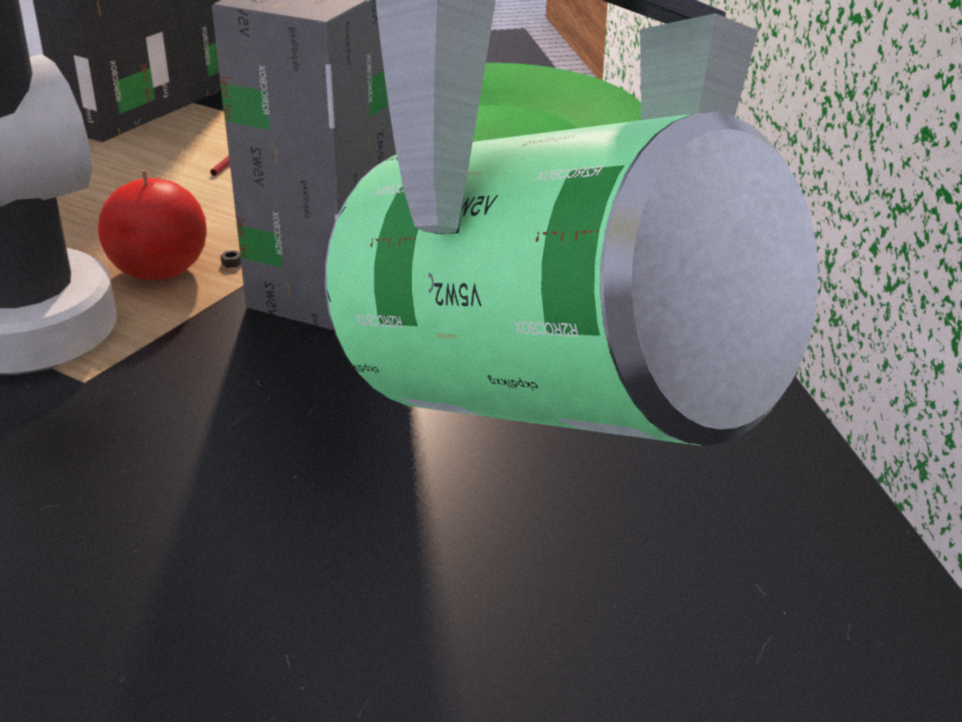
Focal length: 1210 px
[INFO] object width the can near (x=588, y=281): 71 millimetres
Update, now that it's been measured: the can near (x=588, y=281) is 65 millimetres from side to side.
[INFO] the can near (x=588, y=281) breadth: 65 millimetres
